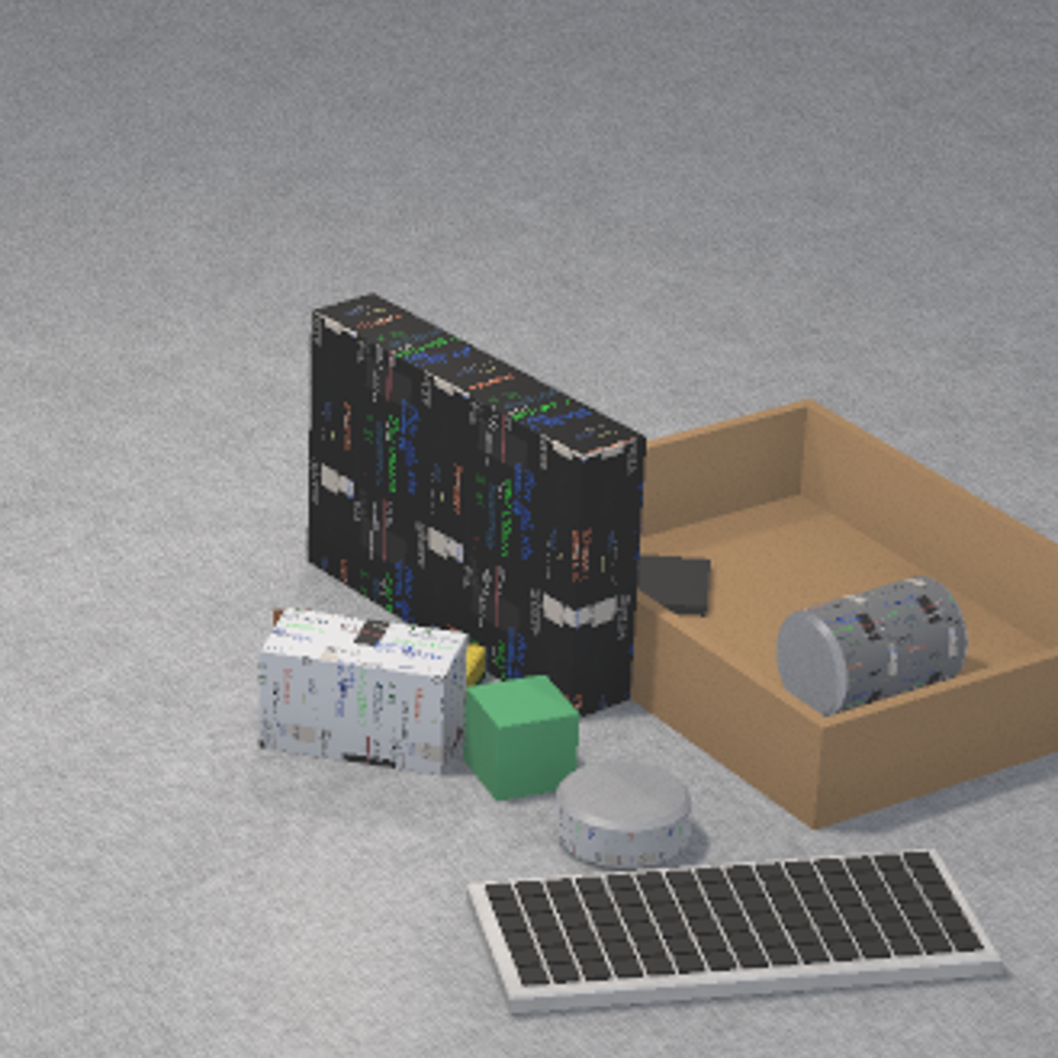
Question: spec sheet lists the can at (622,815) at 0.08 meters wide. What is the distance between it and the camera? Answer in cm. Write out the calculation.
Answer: Actual span ≈ 8.0 cm, as given
Edge pixels: (557, 816), (689, 816)
Apparent span = 689 − 557 = 132 px
Focal length ≈ 3930 px
Depth = focal length × actual span ÷ apparent span = 3930 × 8.0 ÷ 132 = 238.2 cm
